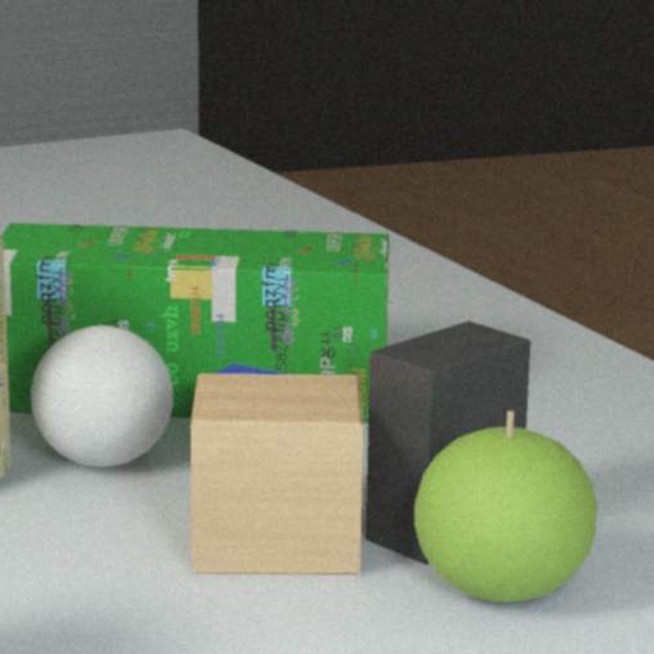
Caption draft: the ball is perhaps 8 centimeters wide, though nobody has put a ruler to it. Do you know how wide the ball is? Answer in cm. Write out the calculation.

Depth ≈ 99.6 cm
Endpoints: (32, 396), (171, 396)
Span in pixels = 171 - 32 = 139 px
Focal length ≈ 2210 px
Physical span = depth × span in pixels / focal length = 99.6 × 139 / 2210 = 6.3 cm
